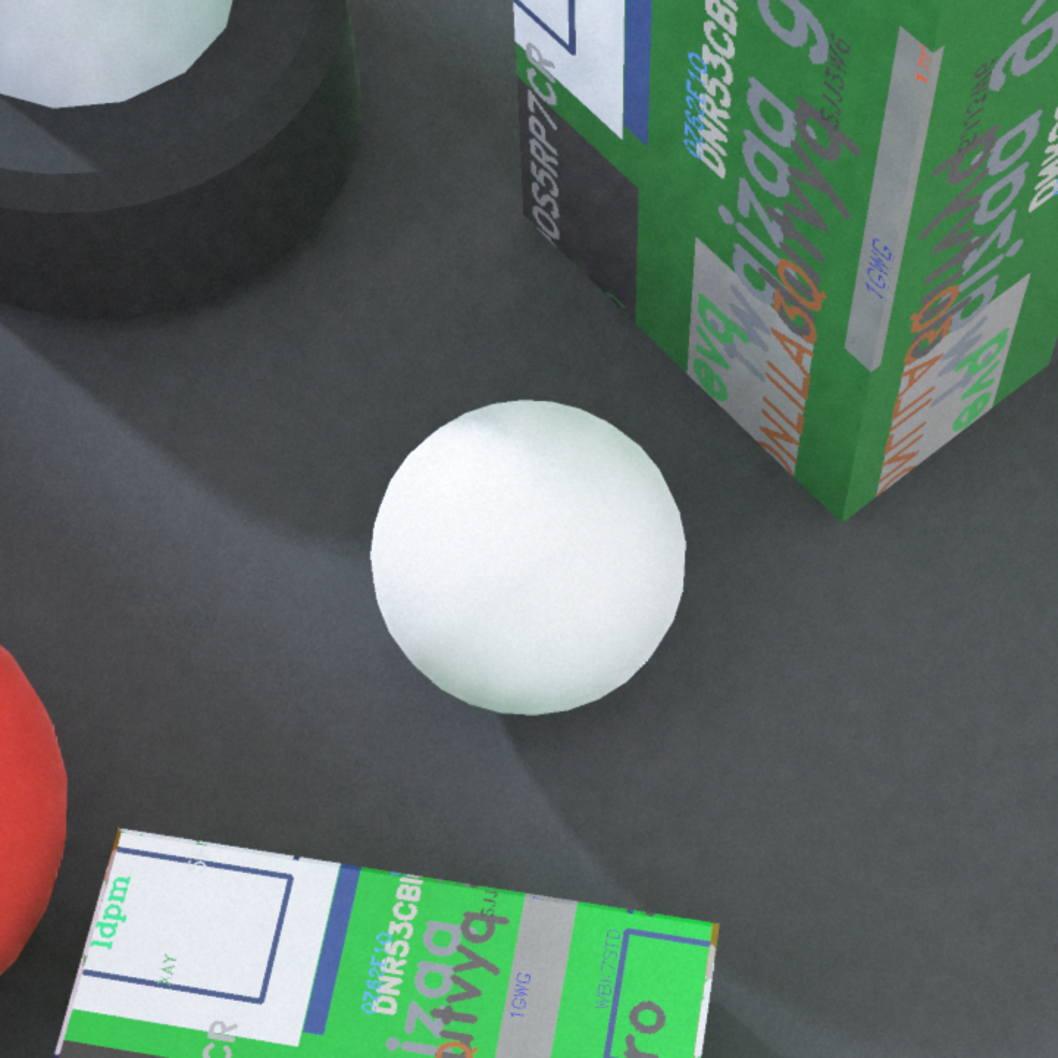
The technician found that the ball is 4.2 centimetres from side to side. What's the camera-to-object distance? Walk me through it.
Real size = 4.2 cm (from the question)
Edges: (418, 447), (639, 668)
Apparent size = √((639 − 418)² + (668 − 447)²) = 313 px
Focal length ≈ 2240 px
Distance = focal length × real size ÷ apparent size = 2240 × 4.2 ÷ 313 = 30.1 cm
